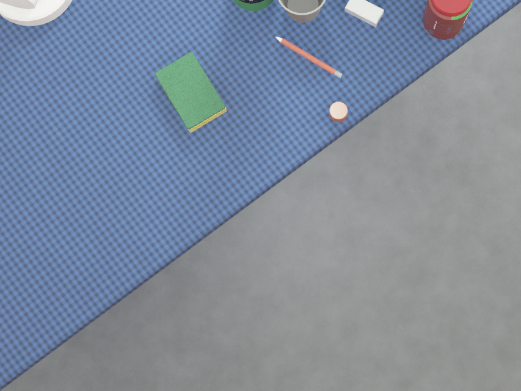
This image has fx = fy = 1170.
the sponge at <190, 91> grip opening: 0.07 metres
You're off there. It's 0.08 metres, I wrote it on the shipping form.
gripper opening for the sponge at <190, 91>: 0.08 metres
